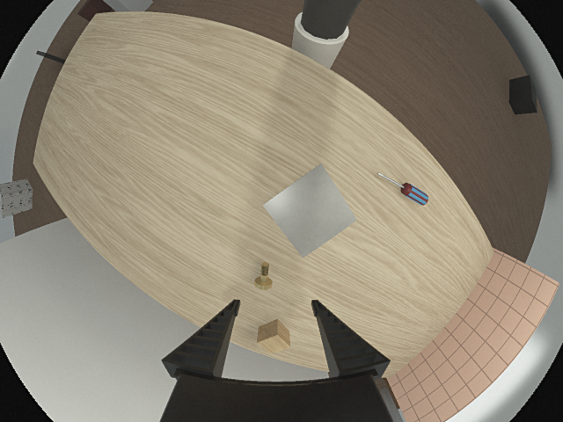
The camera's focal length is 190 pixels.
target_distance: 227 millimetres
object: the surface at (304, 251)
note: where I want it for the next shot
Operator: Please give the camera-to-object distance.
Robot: Roughly 296 millimetres.
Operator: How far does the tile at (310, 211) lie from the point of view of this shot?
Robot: Roughly 283 millimetres.
